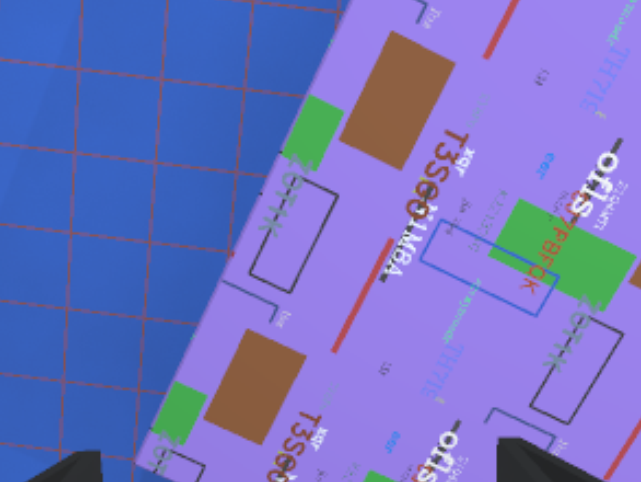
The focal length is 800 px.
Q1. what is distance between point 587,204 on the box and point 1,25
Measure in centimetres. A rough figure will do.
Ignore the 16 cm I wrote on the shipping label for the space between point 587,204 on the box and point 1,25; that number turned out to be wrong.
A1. ~17 cm

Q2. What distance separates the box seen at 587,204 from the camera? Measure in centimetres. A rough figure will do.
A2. Roughly 21 cm from the viewpoint.

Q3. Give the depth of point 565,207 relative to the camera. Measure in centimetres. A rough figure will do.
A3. Roughly 21 cm.

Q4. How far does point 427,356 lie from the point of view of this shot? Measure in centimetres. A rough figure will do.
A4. 22 cm from the camera.

